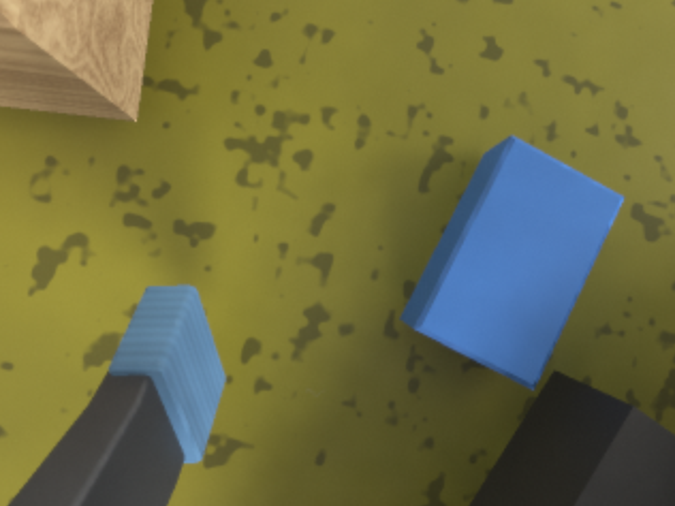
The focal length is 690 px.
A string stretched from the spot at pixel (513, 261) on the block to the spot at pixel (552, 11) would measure 5.8 centimetres.
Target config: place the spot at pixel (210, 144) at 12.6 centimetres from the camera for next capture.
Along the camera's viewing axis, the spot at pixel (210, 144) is 13.2 centimetres out.
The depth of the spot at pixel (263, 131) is 13.3 centimetres.
